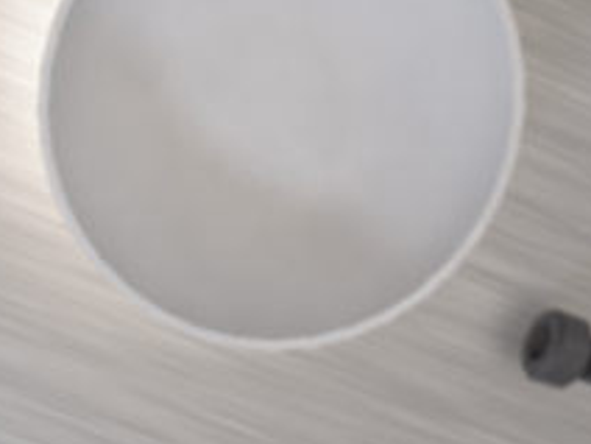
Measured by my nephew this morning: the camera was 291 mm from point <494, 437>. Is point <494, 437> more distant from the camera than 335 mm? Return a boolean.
false

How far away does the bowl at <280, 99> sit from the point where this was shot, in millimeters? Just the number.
264

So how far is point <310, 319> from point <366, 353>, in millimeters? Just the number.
34

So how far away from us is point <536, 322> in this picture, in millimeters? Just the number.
284

